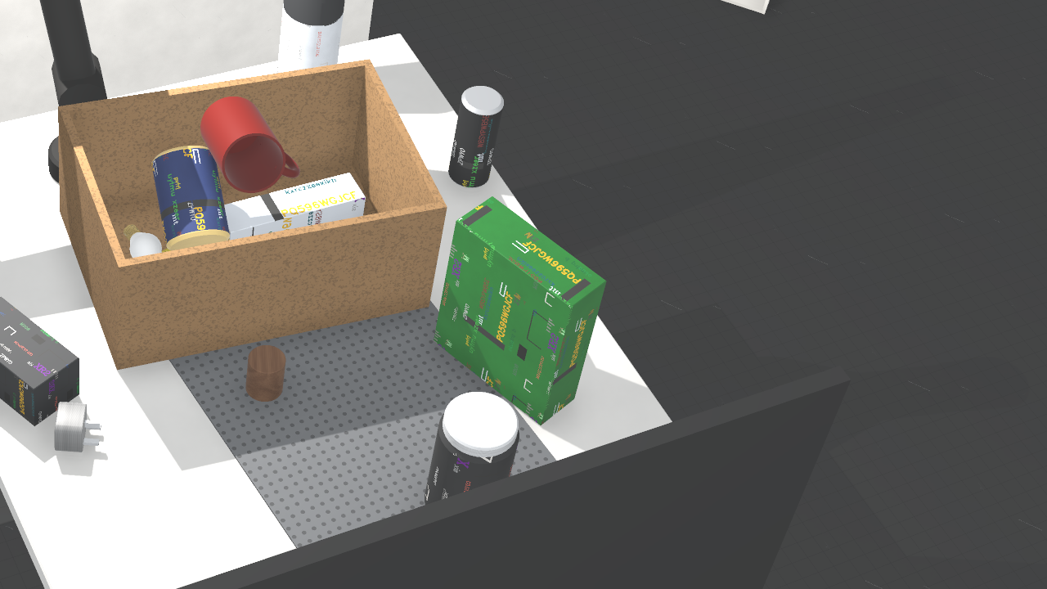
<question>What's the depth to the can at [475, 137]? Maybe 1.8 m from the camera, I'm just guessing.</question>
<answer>roughly 2.52 m</answer>
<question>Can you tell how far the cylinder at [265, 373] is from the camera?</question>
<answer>roughly 2.26 m</answer>
